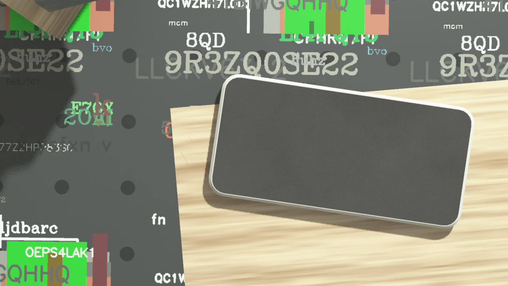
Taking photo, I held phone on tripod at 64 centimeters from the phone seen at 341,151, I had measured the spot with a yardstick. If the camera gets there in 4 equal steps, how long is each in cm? 16 centimeters
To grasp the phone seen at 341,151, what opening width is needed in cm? Approximately 7.8 centimeters
